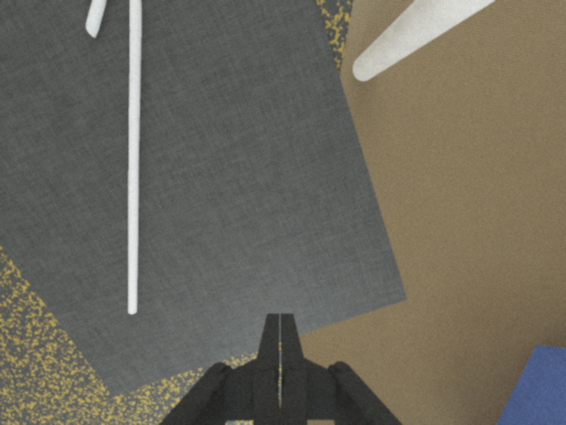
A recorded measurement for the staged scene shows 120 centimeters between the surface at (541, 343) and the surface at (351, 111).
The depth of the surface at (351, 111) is 82.1 centimeters.
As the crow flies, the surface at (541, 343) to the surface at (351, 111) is 120 centimeters.
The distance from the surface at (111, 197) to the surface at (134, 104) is 5.9 centimeters.
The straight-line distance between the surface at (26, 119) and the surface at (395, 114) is 87 centimeters.
